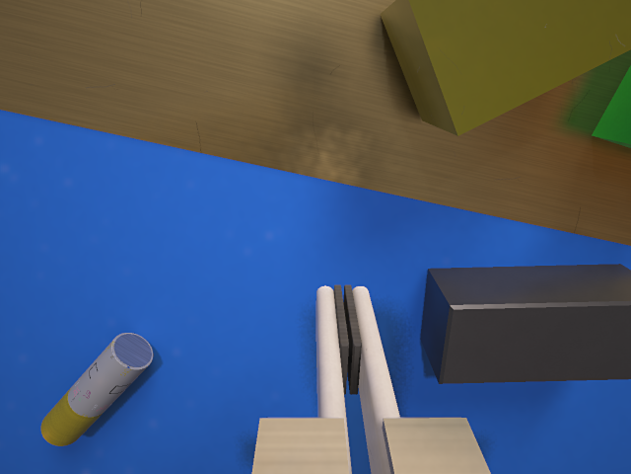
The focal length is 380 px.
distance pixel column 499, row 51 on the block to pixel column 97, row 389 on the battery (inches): 8.4
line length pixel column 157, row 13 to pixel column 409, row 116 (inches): 4
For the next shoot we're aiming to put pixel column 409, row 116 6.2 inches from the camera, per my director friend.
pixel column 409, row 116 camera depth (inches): 6
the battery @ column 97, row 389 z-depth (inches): 7.1
